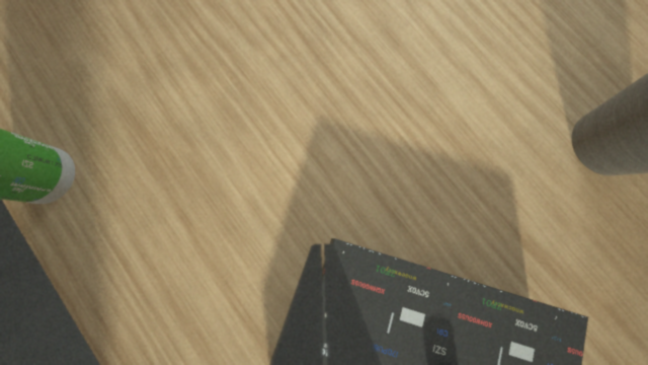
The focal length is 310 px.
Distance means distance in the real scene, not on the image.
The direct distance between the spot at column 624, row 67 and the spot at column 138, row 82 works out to 48.7 cm.
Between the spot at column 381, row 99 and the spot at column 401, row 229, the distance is 12.7 cm.
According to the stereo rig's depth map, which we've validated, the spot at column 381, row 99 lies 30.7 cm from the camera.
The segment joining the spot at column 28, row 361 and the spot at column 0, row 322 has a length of 16 cm.
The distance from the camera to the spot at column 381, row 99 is 30.7 cm.
